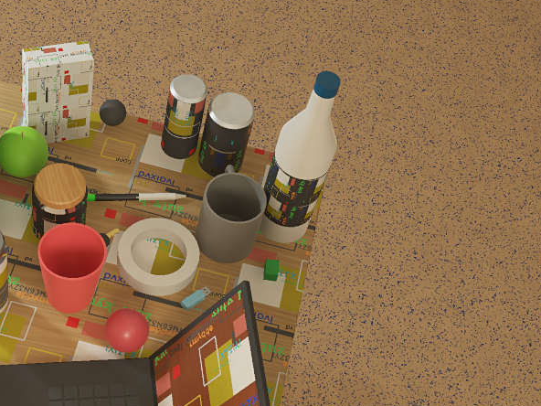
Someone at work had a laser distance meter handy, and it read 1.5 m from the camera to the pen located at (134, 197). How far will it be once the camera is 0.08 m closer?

1.42 m

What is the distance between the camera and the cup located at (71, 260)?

1.39 m

